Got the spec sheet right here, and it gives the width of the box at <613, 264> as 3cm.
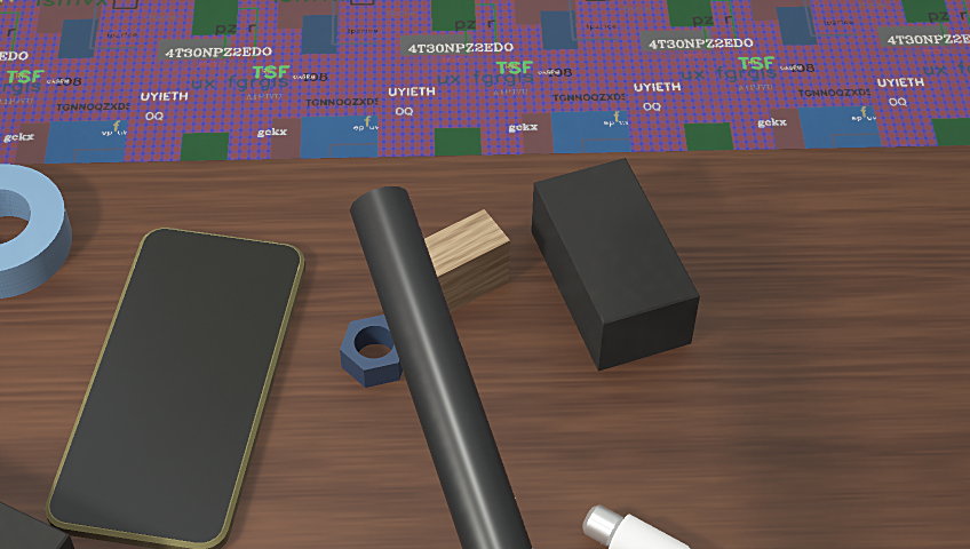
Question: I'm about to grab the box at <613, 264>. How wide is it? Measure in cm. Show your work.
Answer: True span = 3.0 cm, as given
No estimate is needed, so the answer is 3.0 cm.
